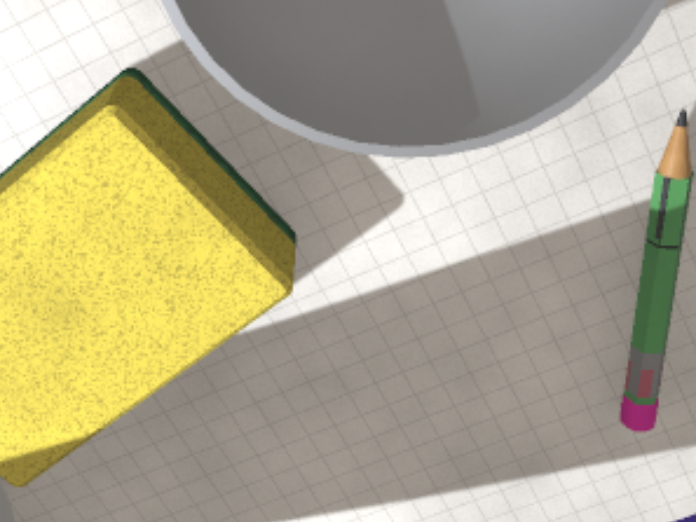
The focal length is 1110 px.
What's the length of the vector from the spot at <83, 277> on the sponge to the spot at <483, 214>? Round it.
0.12 m
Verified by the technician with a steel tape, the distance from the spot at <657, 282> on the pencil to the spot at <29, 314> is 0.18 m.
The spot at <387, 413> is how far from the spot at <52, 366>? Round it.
0.11 m
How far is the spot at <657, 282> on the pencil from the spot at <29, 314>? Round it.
0.18 m
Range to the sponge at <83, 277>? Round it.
0.3 m
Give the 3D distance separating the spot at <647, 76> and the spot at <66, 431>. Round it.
0.2 m
